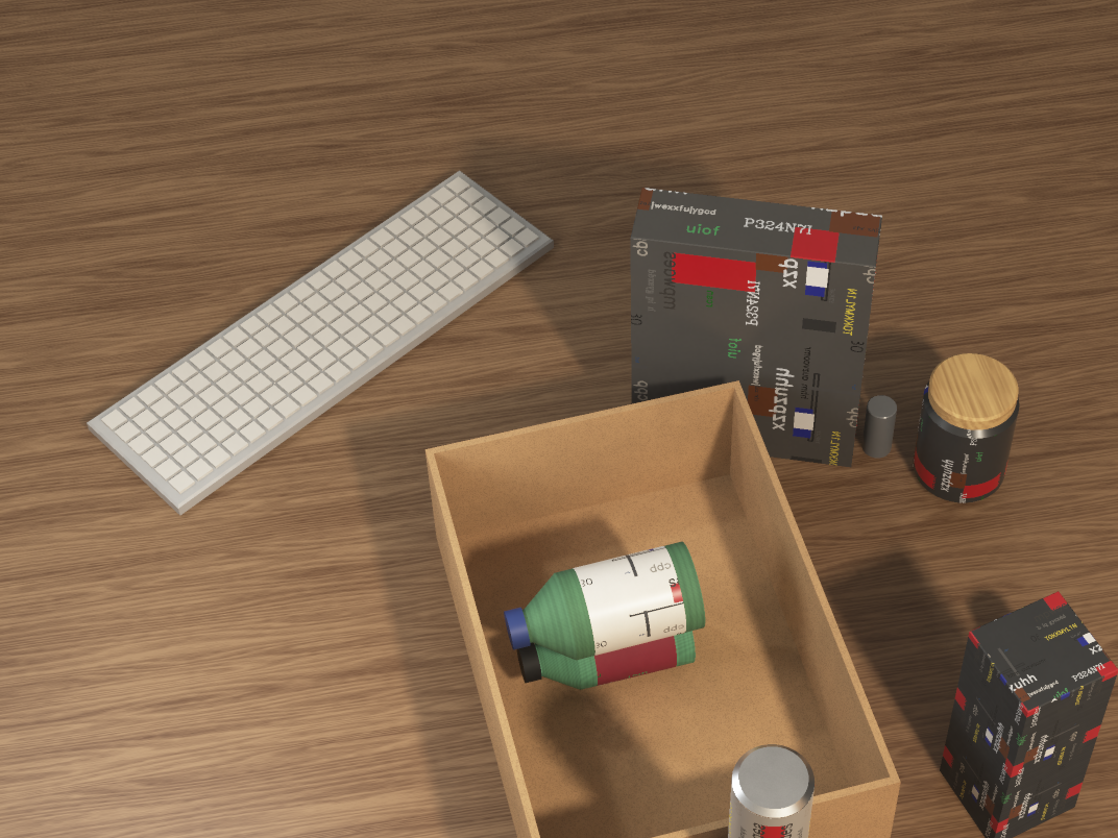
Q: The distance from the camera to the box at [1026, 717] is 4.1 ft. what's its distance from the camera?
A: 4.1 ft
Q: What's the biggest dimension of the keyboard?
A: approximately 1.2 ft
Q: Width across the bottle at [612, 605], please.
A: approximately 0.2 ft
